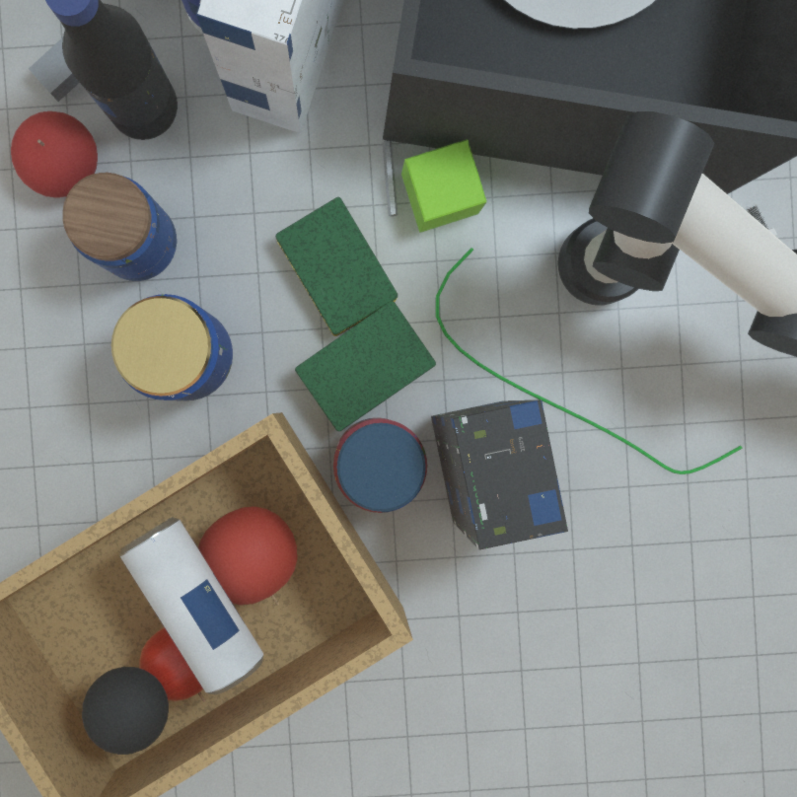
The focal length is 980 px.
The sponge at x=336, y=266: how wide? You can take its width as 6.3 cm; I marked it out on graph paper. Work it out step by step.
True size ~ 6.3 cm (from the question)
No estimate is needed, so the answer is 6.3 cm.
